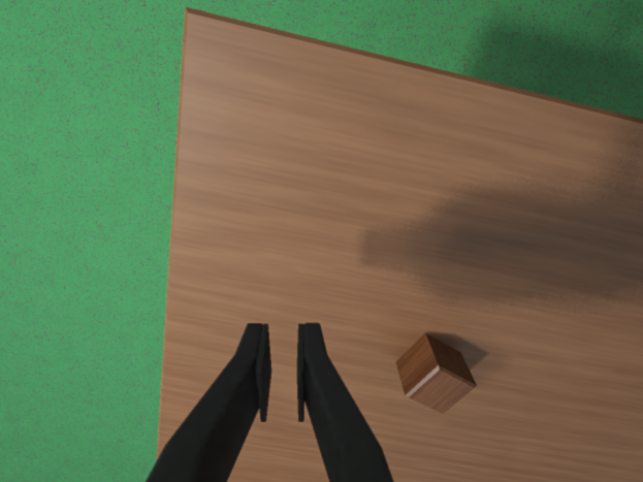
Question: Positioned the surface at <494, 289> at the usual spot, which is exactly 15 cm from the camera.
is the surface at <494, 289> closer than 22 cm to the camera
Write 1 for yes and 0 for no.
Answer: 1

